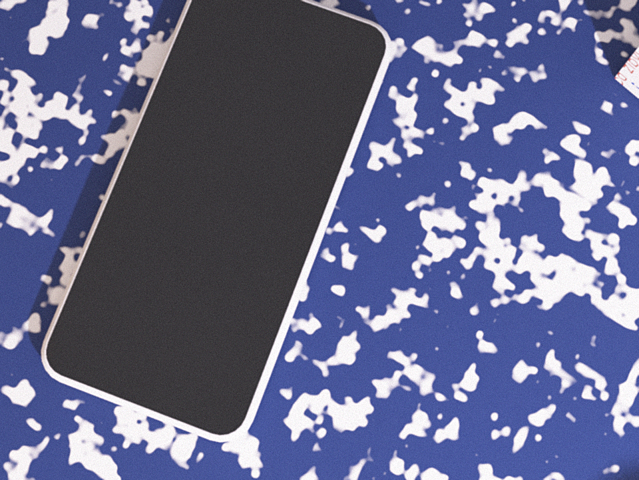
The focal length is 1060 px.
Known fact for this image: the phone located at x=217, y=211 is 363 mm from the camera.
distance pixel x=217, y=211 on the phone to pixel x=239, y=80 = 48 mm
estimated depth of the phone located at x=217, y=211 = 363 mm
